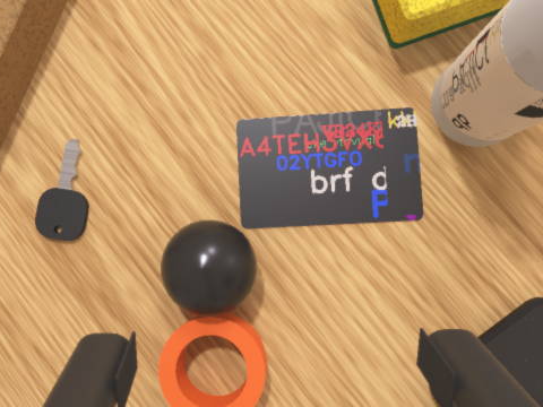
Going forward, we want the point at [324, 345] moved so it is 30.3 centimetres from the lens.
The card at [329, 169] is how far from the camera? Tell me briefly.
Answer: Roughly 24.2 centimetres from the viewpoint.
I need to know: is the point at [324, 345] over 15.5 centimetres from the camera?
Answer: yes
